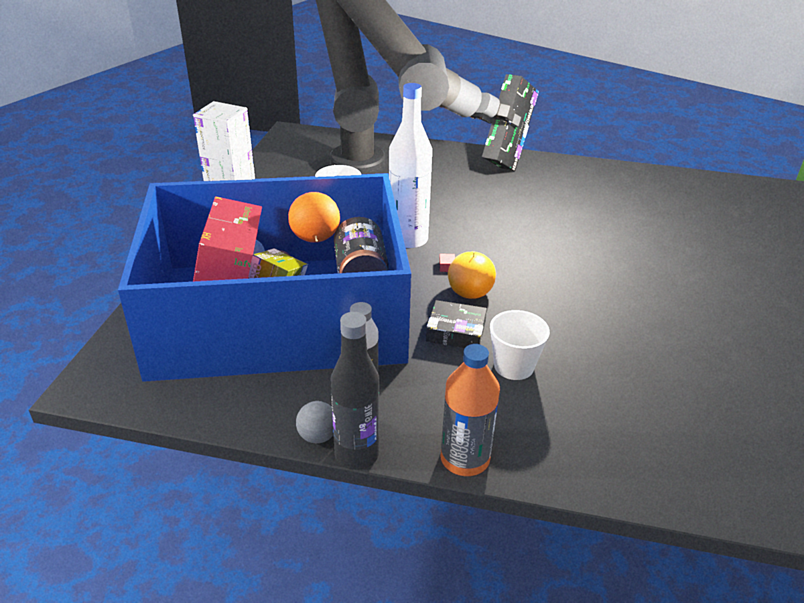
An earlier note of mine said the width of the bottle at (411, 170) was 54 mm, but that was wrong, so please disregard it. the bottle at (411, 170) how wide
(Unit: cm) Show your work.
Distance ~ 131.5 cm
Edge pixels: (389, 165), (431, 165)
Size in pixels = 431 - 389 = 42 px
Focal length ~ 740 px
True size = distance * size in pixels / focal length = 131.5 * 42 / 740 = 7.5 cm
